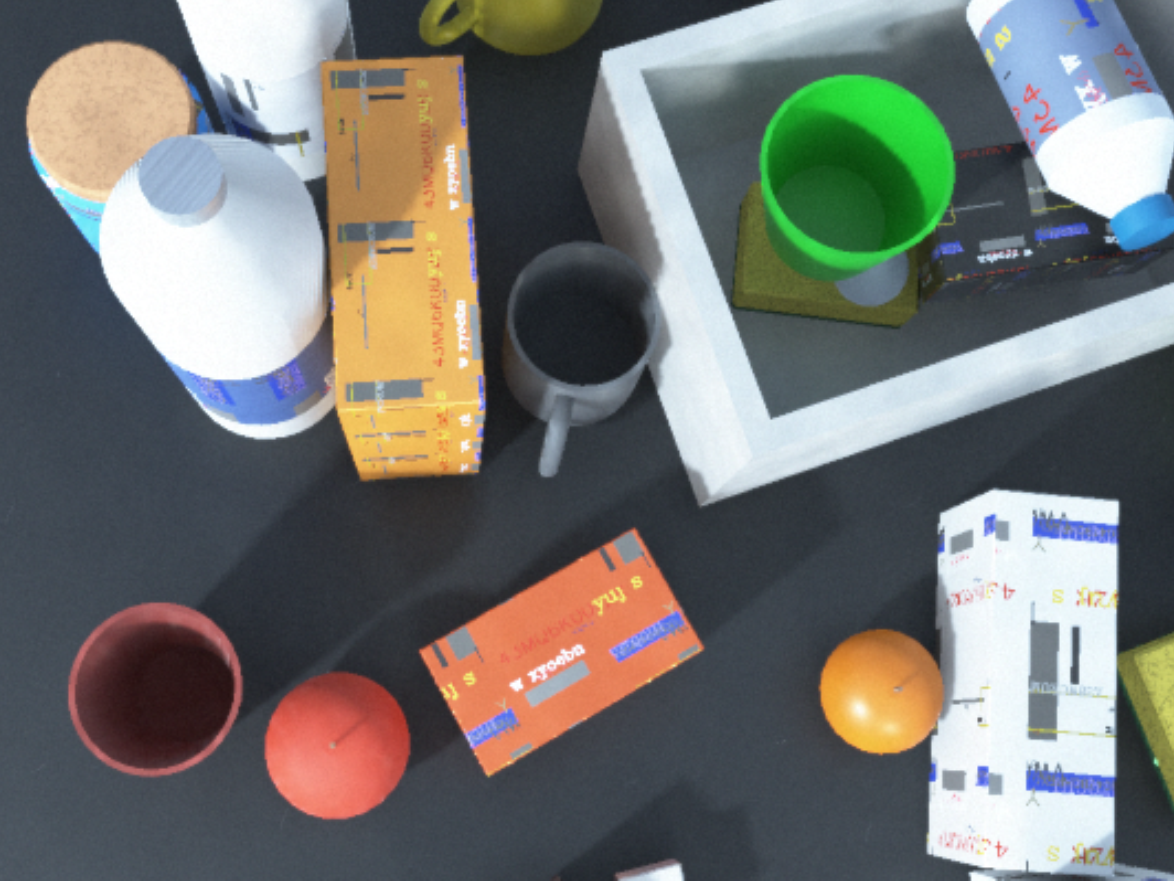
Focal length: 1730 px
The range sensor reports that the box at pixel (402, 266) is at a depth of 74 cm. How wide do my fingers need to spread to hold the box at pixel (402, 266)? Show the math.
Distance from the camera ≈ 74.0 cm, as given
Edges: (332, 271), (476, 264)
Span in the image = √((476 − 332)² + (271 − 264)²) = 144 px
Actual span = distance from the camera × span in the image / focal length = 74.0 × 144 / 1730 = 6.2 cm
